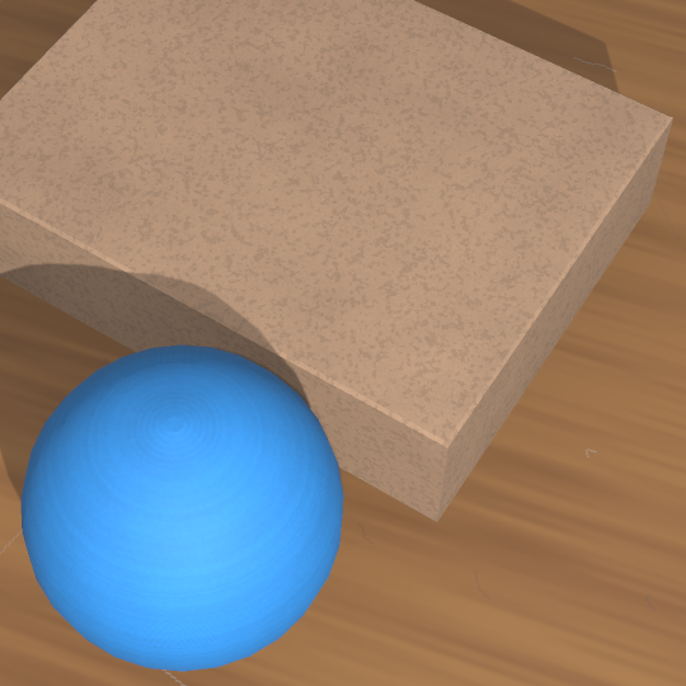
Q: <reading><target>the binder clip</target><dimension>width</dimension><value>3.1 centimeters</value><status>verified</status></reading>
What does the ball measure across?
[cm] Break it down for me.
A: Distance: about 35.6 cm
Edges: (48, 419), (315, 596)
Size in pixels = sqrt((315 - 48)^2 + (596 - 419)^2) = 320 px
Focal length: about 1780 px
Physical size = distance * size in pixels / focal length = 35.6 * 320 / 1780 = 6.4 cm
